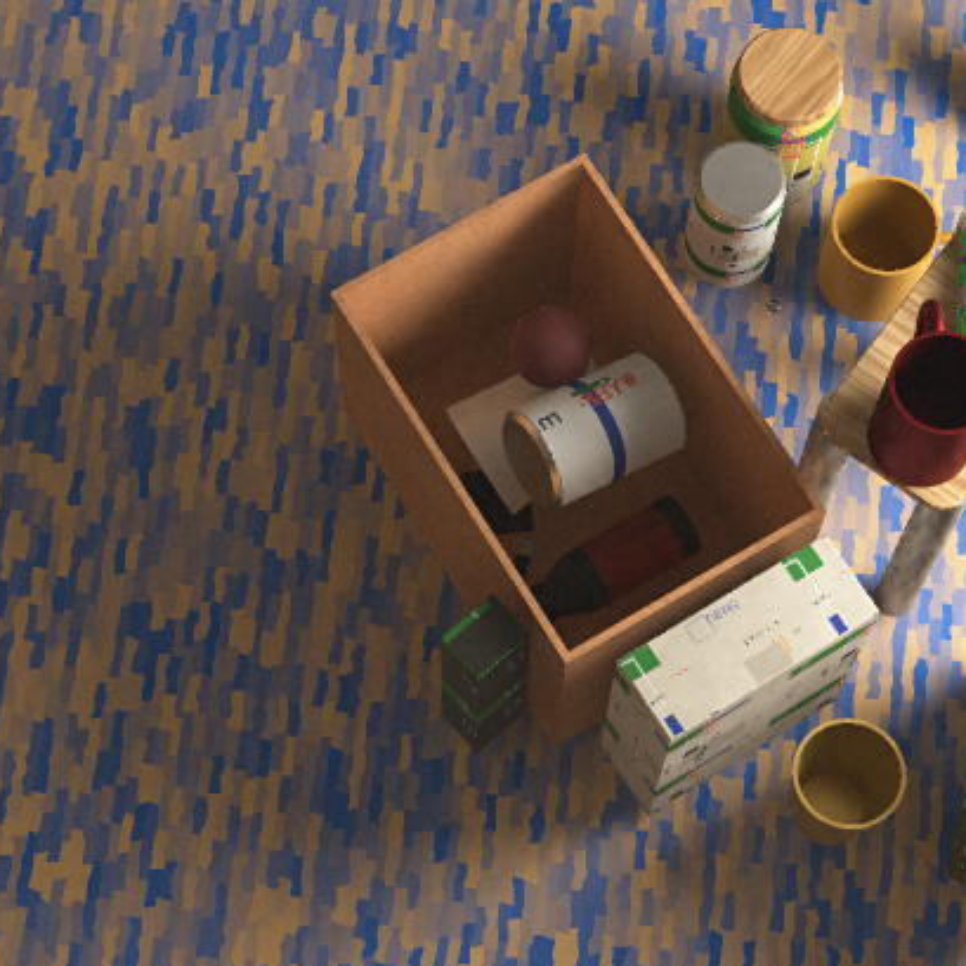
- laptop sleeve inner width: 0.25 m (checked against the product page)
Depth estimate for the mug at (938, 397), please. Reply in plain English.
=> The camera is 1.76 m from the mug at (938, 397).
